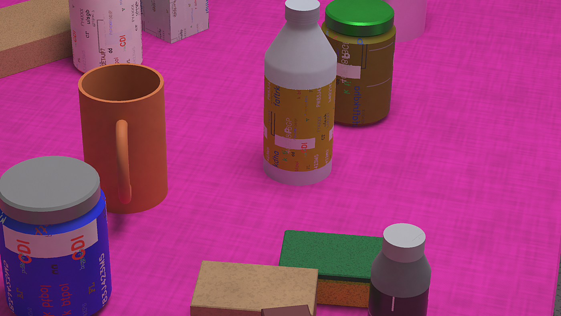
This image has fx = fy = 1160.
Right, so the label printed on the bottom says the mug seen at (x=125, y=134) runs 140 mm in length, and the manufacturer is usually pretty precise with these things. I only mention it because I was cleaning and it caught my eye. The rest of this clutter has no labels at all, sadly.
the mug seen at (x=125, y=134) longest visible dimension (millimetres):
140
